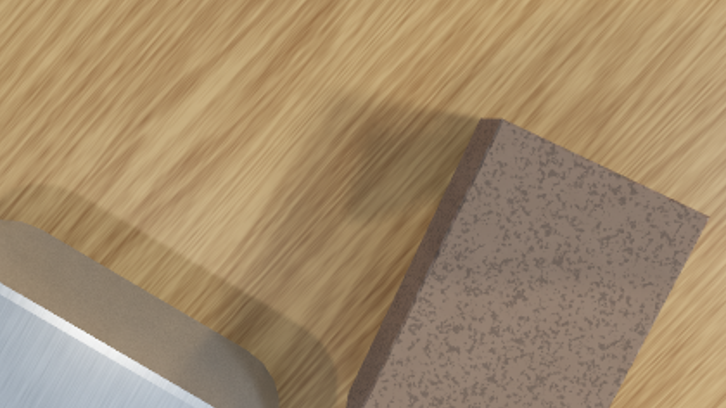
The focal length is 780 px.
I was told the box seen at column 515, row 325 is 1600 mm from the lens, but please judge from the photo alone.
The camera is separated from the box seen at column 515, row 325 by 239 mm.
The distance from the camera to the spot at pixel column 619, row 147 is 287 mm.
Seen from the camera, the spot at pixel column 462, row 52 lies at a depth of 285 mm.
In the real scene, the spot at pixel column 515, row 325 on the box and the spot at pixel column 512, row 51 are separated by 104 mm, point to point.
